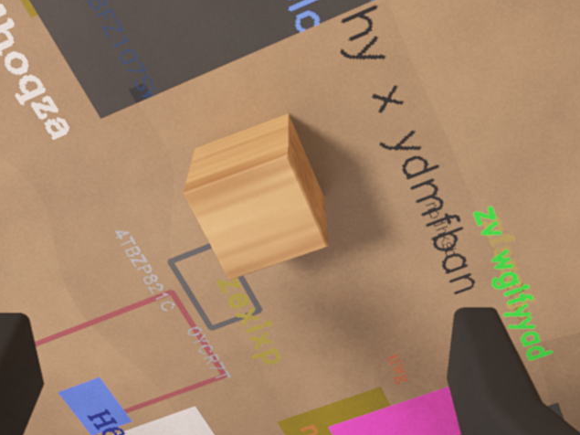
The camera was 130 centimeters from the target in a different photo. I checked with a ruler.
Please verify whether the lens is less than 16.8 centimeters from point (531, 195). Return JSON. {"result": false}
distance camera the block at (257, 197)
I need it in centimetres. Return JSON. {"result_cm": 18.8}
